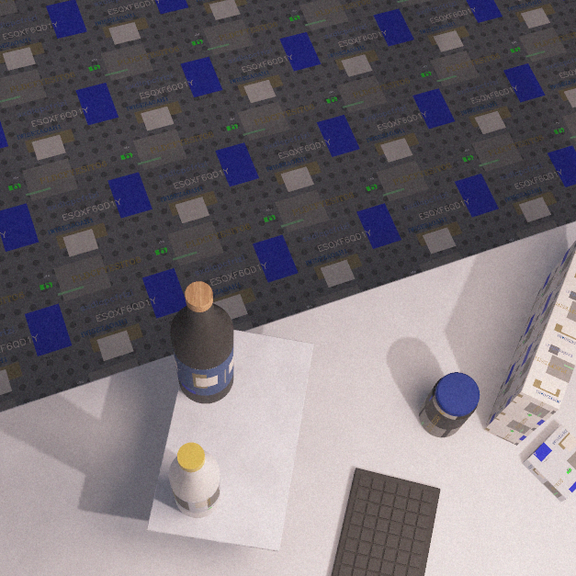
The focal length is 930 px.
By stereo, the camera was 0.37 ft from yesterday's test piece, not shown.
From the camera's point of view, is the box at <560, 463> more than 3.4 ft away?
yes
